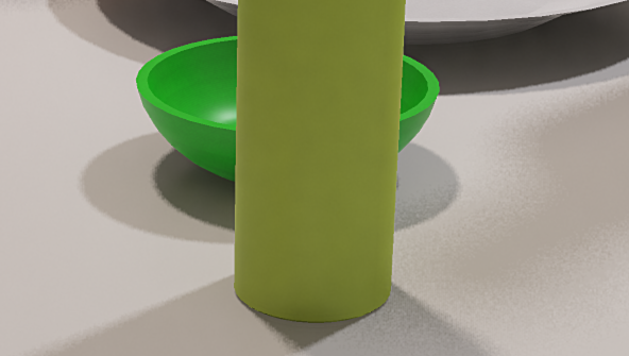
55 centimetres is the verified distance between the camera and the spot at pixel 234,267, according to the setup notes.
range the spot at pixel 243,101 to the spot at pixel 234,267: 5.7 centimetres
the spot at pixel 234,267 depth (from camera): 55 centimetres
